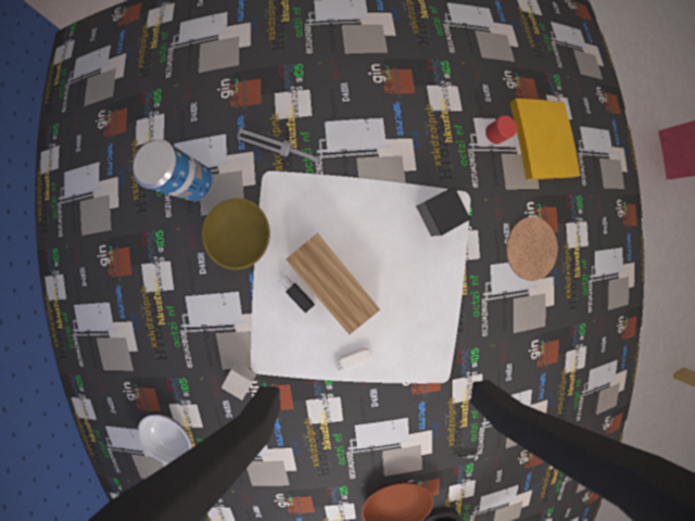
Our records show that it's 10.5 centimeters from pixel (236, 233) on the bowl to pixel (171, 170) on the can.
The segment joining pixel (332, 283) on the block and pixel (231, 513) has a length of 33.5 centimeters.
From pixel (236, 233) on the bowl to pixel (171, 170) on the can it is 10.5 centimeters.
